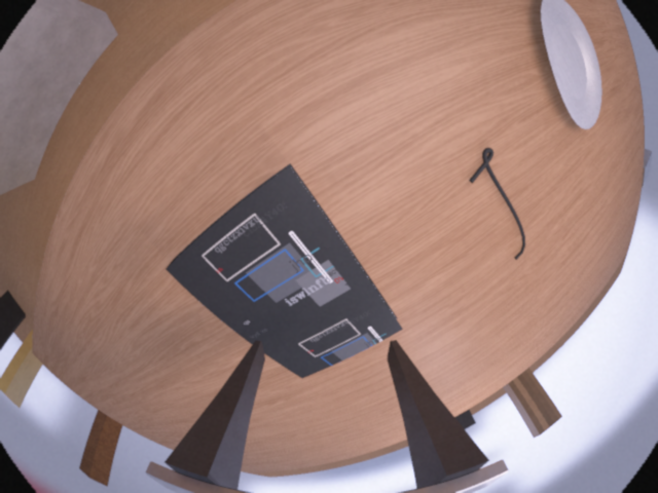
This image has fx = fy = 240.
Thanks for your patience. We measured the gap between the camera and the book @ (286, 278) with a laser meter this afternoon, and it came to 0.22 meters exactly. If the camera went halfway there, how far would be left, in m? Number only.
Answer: 0.11
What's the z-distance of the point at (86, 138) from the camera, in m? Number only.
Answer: 0.64
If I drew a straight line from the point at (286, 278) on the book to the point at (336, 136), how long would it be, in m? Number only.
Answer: 0.14
